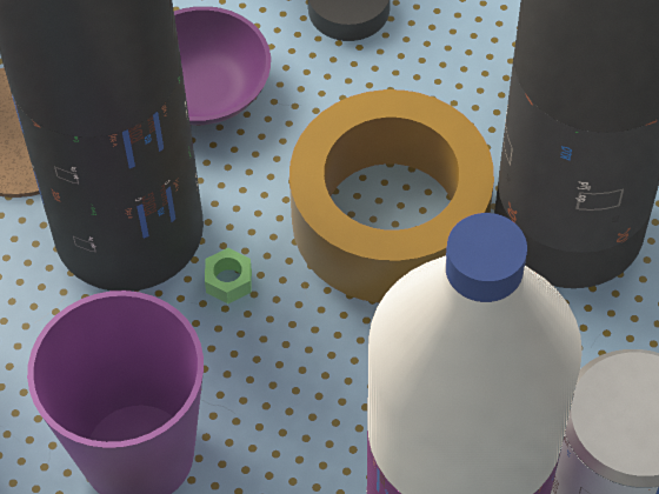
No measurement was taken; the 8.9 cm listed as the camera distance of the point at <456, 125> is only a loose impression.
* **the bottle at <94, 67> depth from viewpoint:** 83.9 cm.
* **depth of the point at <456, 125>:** 101.6 cm.
